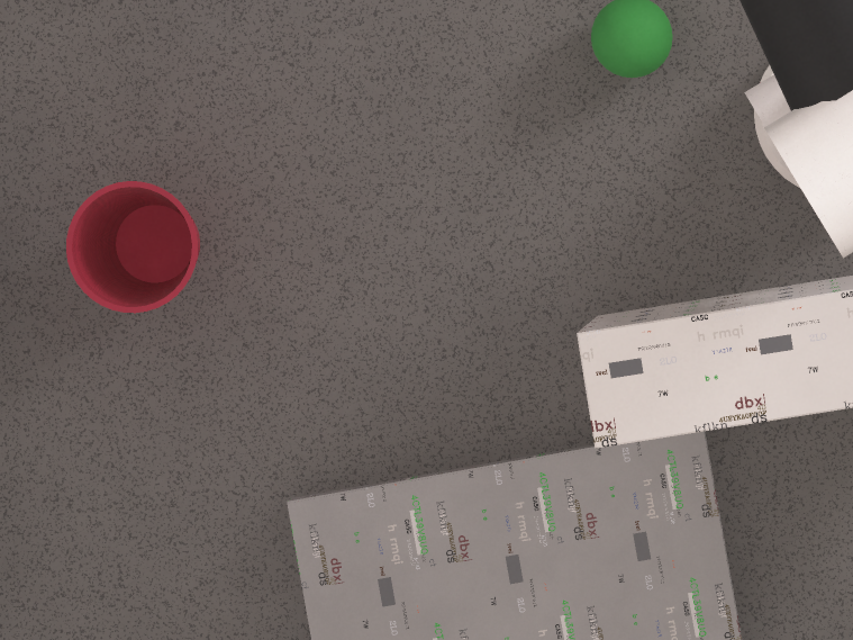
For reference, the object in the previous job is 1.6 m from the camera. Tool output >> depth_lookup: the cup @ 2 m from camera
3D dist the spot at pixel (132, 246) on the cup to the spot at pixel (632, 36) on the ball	0.21 m.
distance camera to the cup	2 m.
